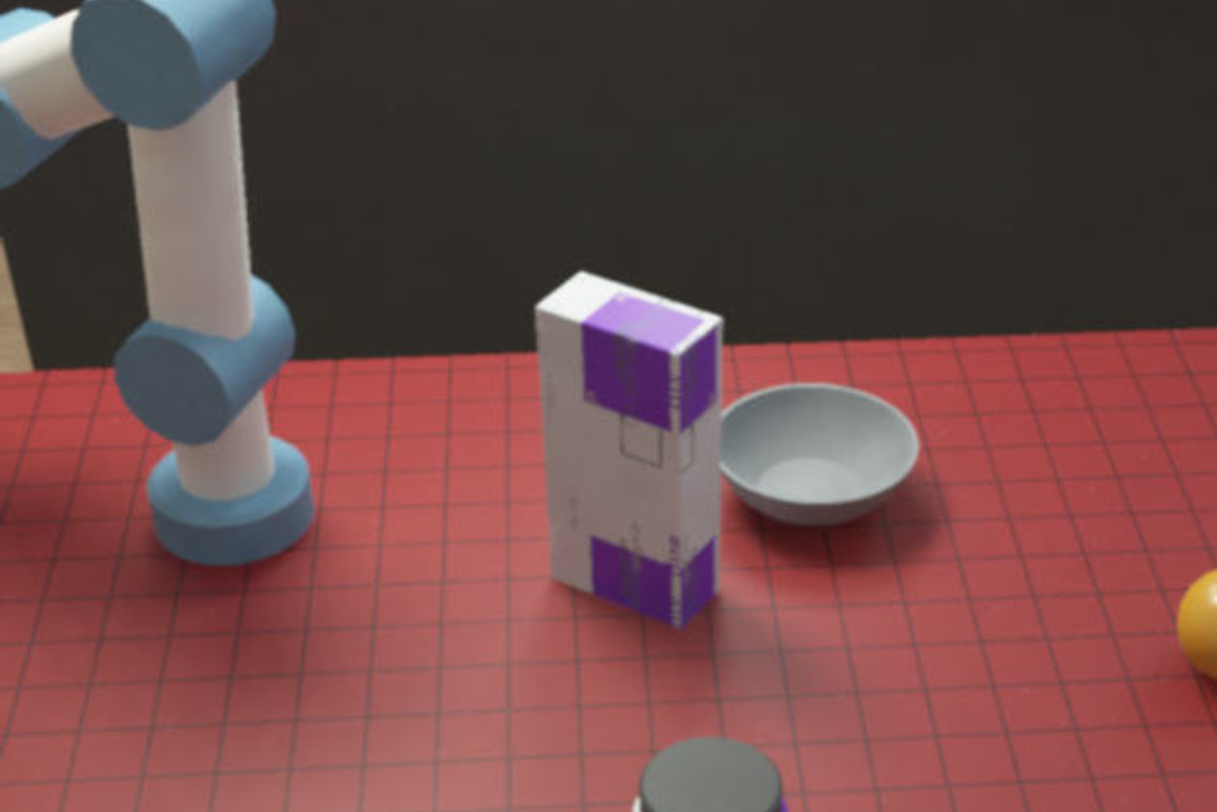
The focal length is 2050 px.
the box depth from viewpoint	107.4 centimeters
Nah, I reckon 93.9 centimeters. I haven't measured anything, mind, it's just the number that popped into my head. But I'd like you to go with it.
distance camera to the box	107.4 centimeters
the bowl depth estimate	125.7 centimeters
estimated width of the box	9.7 centimeters
